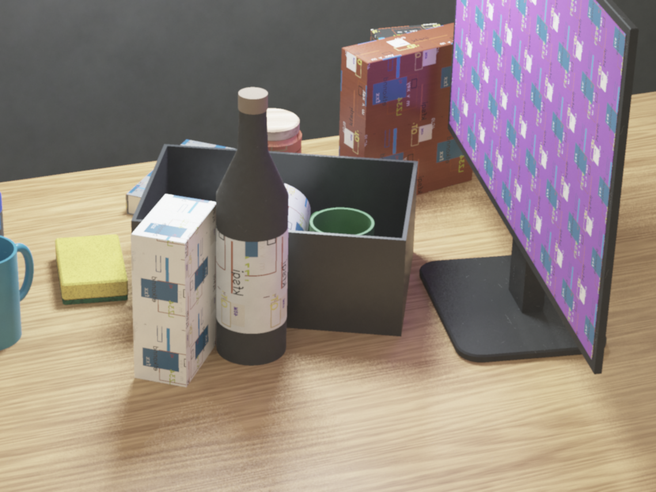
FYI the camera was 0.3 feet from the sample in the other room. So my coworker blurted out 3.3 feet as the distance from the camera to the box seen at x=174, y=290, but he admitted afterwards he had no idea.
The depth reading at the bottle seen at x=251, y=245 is 6.5 feet.
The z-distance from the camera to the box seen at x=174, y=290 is 6.4 feet.
